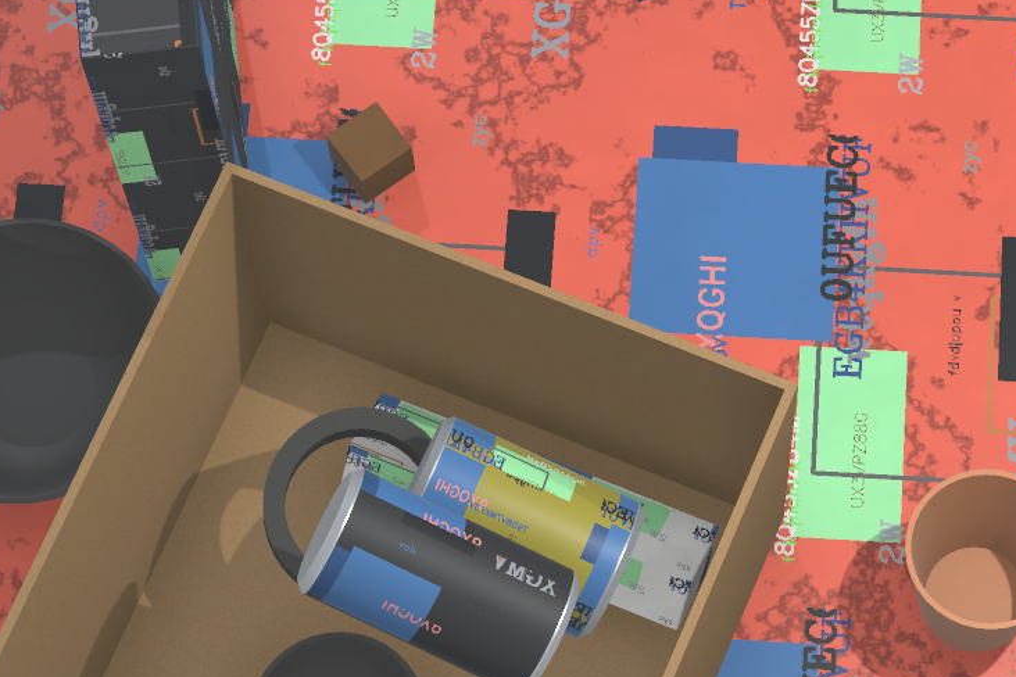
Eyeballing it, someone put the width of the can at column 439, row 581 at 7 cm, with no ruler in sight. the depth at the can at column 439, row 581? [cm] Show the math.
Actual size ~ 6.5 cm
Endpoints: (409, 644), (468, 520)
Size in pixels = sqrt((468 - 409)**2 + (644 - 520)**2) = 137 px
Focal length ~ 4080 px
Distance = focal length * actual size / size in pixels = 4080 * 6.5 / 137 = 193.6 cm
